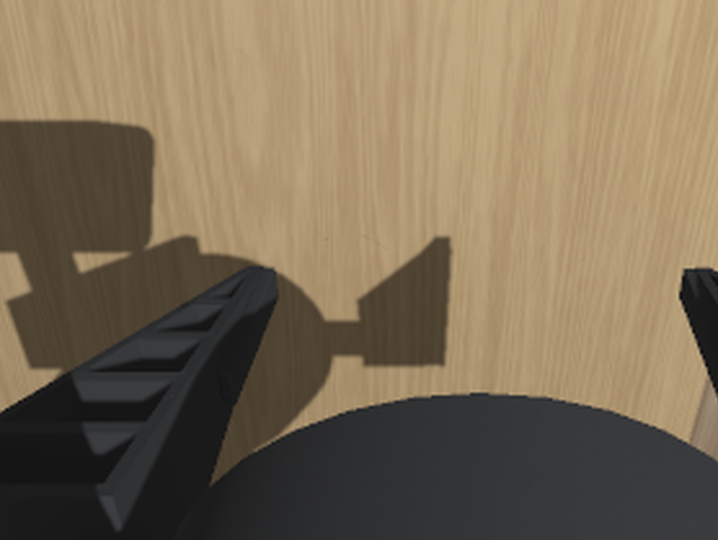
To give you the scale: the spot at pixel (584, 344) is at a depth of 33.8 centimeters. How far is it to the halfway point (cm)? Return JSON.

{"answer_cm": 16.9}

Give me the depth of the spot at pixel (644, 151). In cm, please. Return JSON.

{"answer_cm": 28.5}

